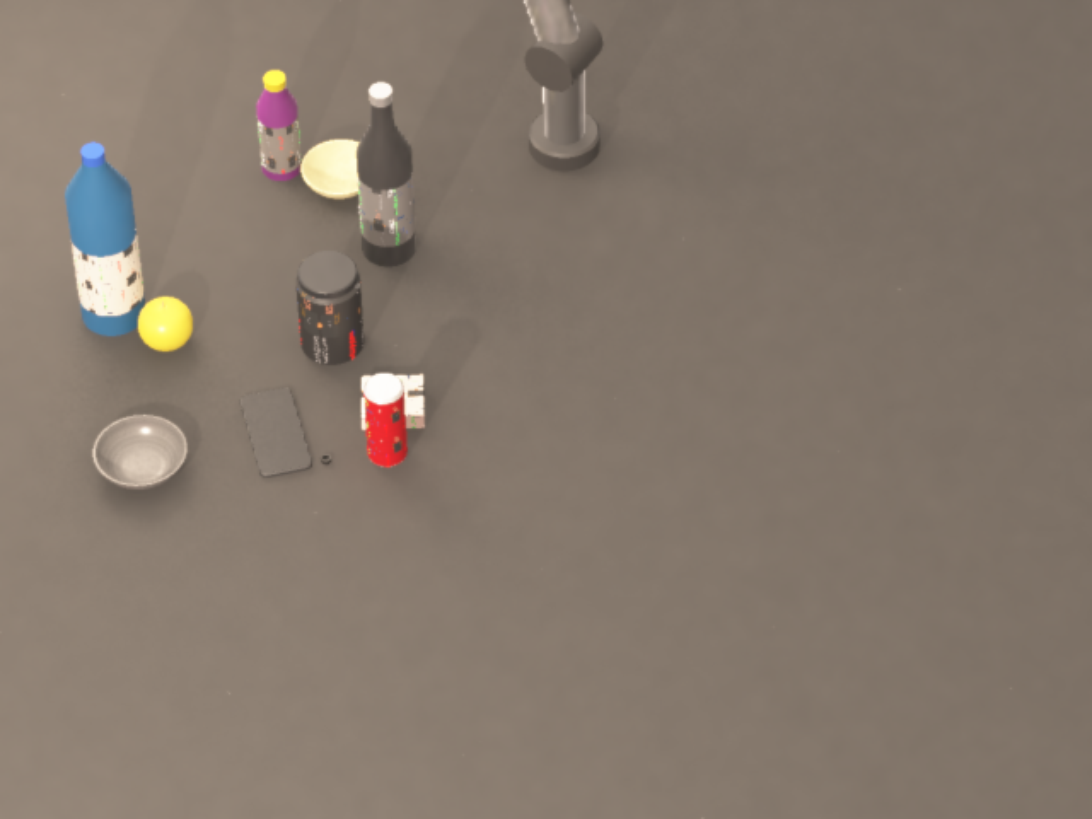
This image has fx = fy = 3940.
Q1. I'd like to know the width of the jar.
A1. 0.08 meters wide.

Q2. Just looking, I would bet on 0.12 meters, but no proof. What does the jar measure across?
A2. 0.08 meters

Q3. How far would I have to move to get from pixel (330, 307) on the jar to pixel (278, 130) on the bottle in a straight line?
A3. 0.37 meters

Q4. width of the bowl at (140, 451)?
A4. 0.12 meters, roughly.

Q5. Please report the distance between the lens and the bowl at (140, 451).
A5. Roughly 5.22 meters from the viewpoint.

